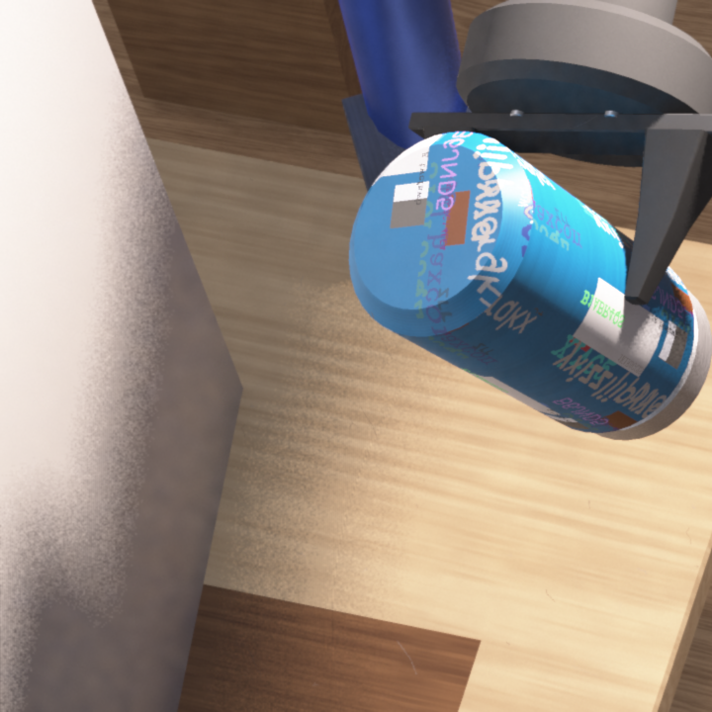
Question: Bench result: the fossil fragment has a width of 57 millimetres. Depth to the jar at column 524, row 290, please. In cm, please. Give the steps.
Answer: Real size ~ 5.9 cm
Opposite edges: (472, 375), (592, 211)
Apparent size = sqrt((592 - 472)**2 + (375 - 211)**2) = 203 px
Focal length ~ 2070 px
Depth = focal length * real size / apparent size = 2070 * 5.9 / 203 = 60.2 cm
